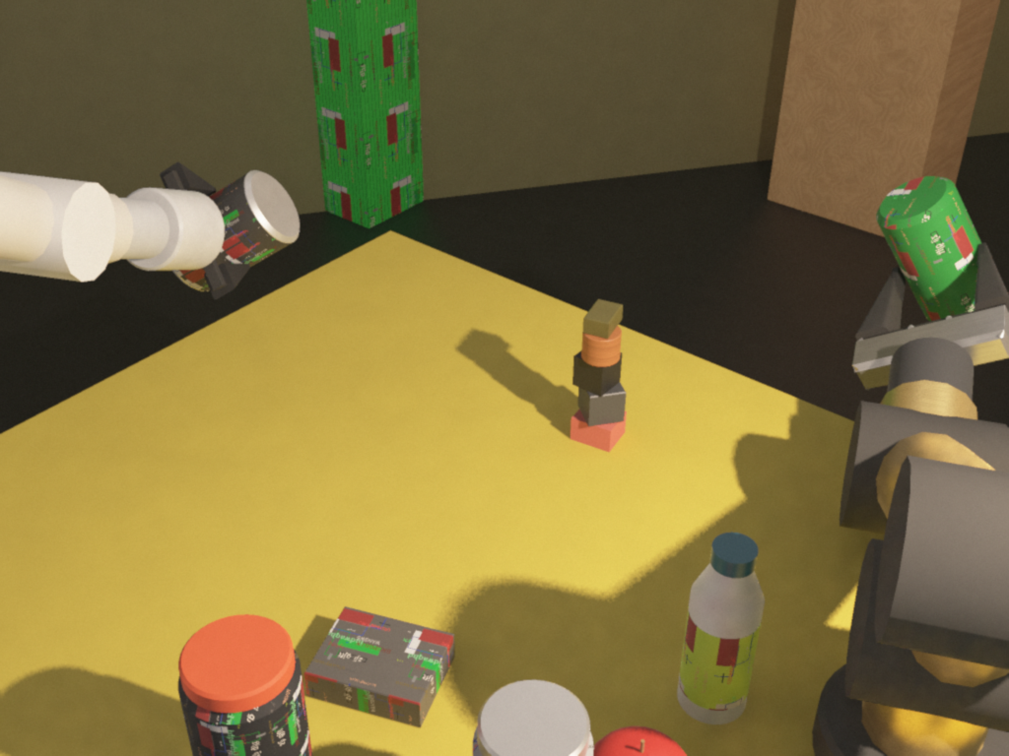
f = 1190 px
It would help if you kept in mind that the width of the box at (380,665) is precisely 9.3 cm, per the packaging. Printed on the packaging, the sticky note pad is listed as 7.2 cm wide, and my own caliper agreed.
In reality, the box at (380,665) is 9.3 cm wide.
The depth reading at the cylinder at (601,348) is 104 cm.
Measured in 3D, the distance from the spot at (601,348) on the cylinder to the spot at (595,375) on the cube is 3.1 cm.
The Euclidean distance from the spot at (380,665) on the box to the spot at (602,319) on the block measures 36 cm.
